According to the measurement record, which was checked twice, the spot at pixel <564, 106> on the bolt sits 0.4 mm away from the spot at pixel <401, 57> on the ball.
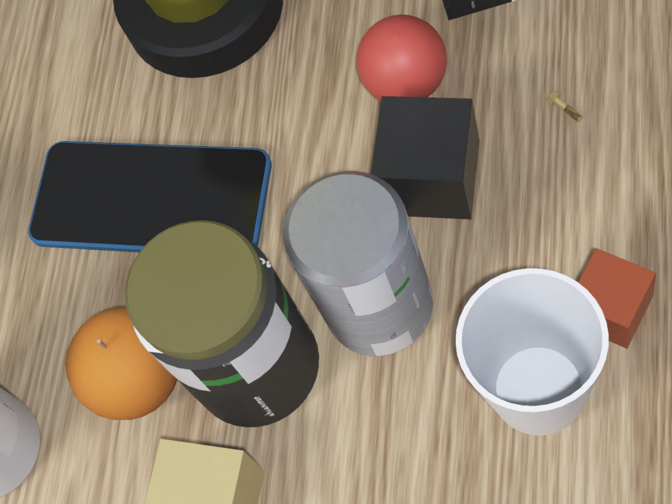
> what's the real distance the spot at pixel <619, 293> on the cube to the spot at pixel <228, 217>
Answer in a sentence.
They're about 248 mm apart.
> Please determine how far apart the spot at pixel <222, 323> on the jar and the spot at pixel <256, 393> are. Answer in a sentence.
It's about 78 mm.
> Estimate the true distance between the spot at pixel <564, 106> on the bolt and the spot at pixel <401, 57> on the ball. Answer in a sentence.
About 107 mm, going by the photo. Is 0.4 mm a typo?
